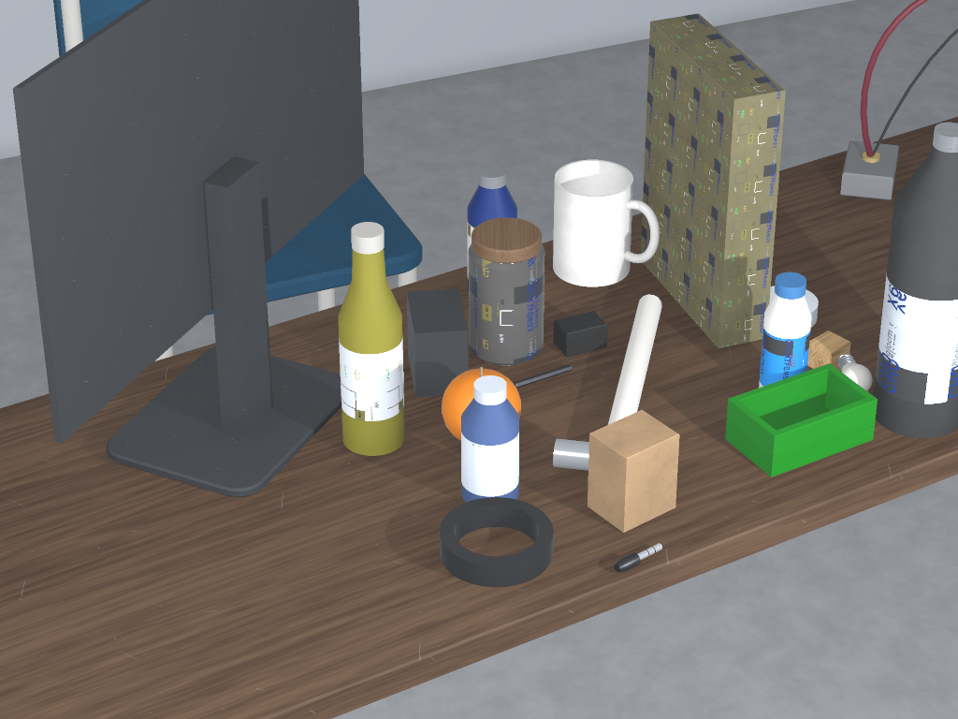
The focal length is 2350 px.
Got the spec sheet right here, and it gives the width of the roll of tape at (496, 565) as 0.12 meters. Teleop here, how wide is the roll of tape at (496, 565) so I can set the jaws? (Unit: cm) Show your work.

Physical span ≈ 12.0 cm (given)
So the width is 12.0 cm.
